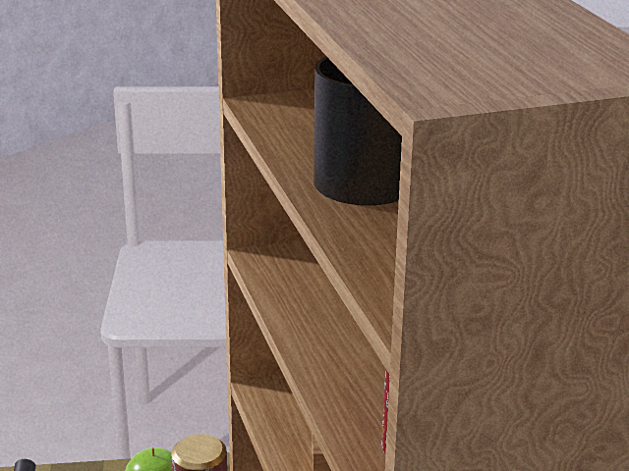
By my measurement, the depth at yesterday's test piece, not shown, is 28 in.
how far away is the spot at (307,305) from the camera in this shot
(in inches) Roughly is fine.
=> Looks like 40 in.
